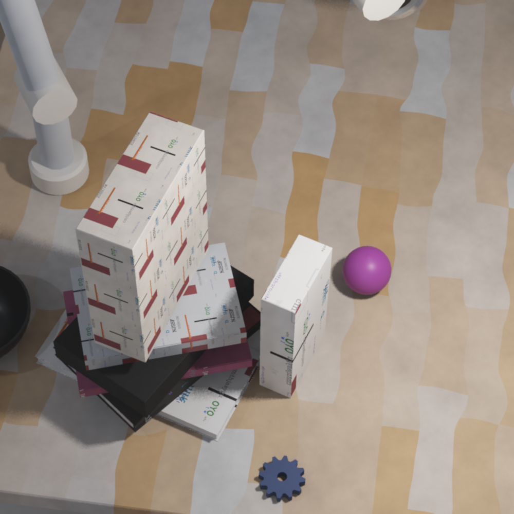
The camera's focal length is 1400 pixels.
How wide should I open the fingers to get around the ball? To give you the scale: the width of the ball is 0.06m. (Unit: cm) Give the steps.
Physical span = 6.0 cm (given)
So the width is 6.0 cm.
